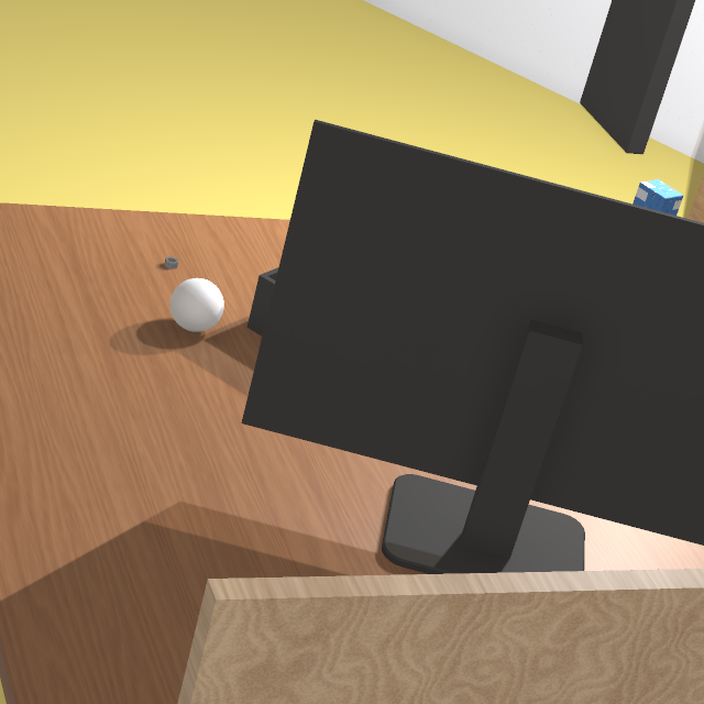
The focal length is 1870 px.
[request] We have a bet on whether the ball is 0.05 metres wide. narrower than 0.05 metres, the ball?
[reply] nope
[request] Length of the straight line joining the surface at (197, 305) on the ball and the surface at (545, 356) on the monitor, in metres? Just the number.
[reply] 0.52
